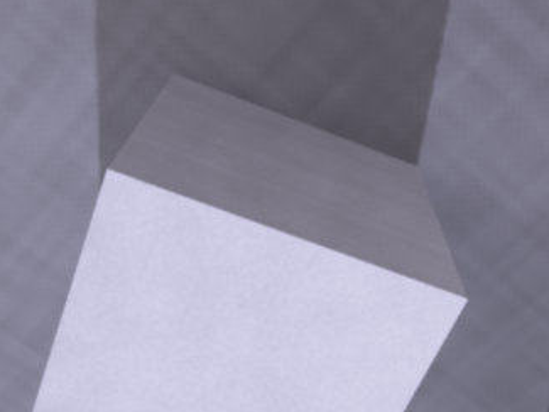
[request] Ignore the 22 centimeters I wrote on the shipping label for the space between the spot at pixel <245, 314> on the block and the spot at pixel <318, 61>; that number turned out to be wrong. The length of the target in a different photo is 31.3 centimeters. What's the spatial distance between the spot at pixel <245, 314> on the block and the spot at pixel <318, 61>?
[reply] Roughly 6.3 centimeters
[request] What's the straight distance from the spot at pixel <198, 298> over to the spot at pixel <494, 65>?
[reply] Roughly 8.1 centimeters
